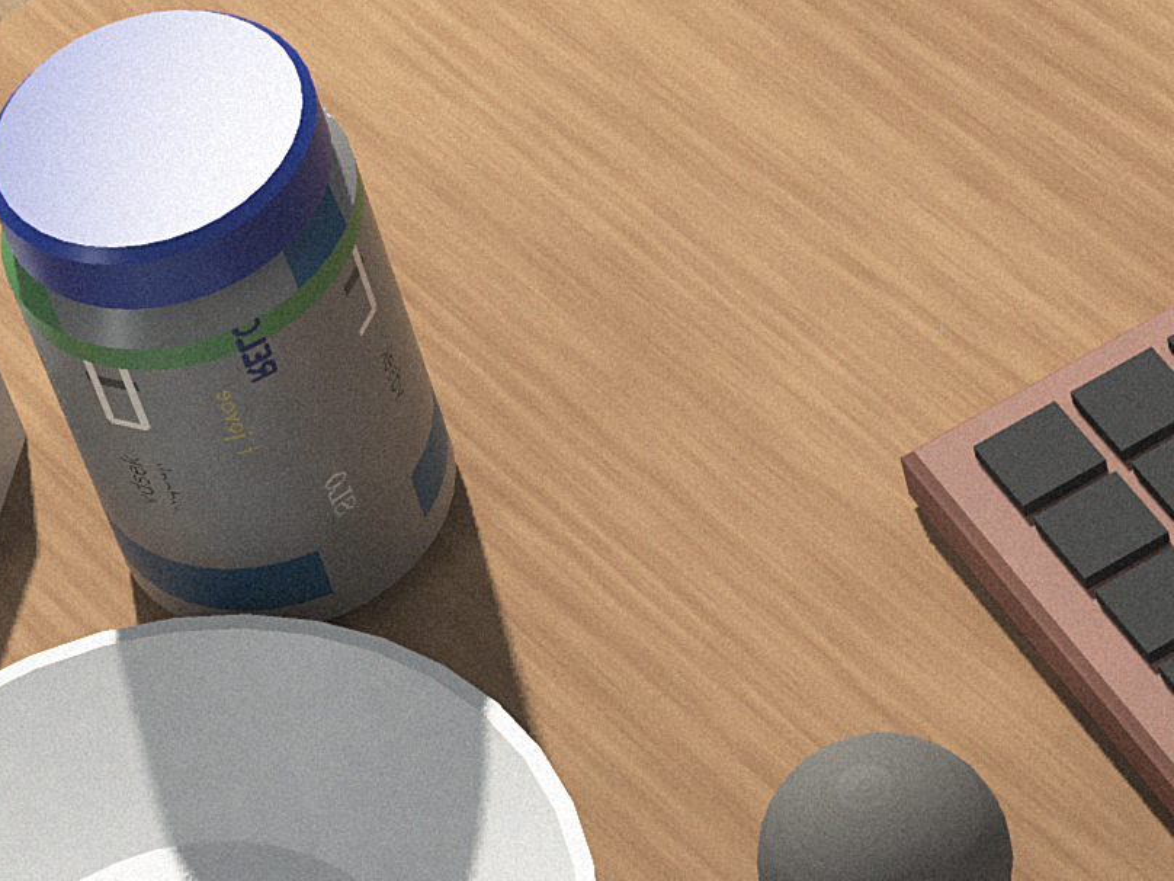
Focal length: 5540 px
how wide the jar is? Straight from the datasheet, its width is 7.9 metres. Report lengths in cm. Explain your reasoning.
7.9 metres can't be right, so I'll go by the picture.
Depth ≈ 91.6 cm
Endpoints: (49, 379), (390, 263)
Size in the image = √((390 - 49)² + (379 - 263)²) = 360 px
Actual size = depth · size in the image / focal length = 91.6 · 360 / 5540 = 6.0 cm
